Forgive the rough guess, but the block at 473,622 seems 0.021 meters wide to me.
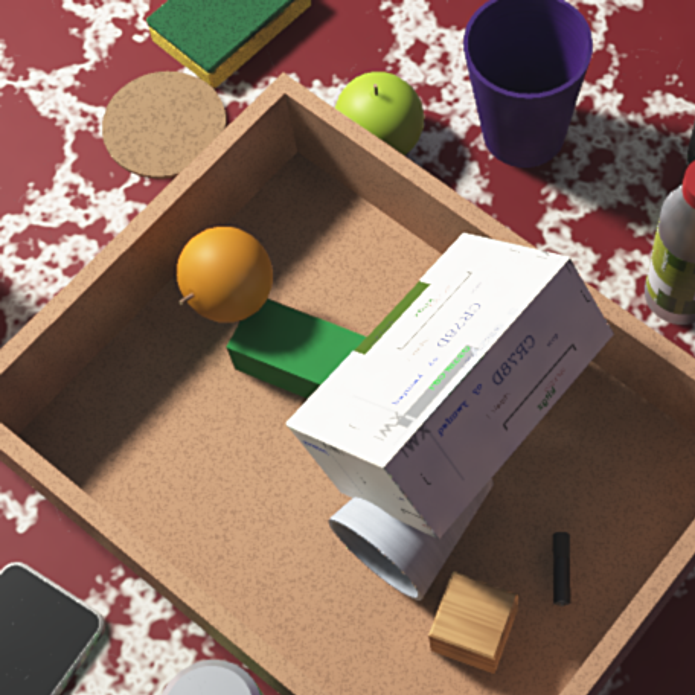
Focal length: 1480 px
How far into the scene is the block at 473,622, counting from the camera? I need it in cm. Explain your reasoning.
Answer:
Physical span ≈ 4.2 cm
Endpoints: (439, 610), (508, 634)
Span in pixels = √((508 − 439)² + (634 − 610)²) = 73 px
Depth = focal length × physical span ÷ span in pixels = 1480 × 4.2 ÷ 73 = 85.2 cm
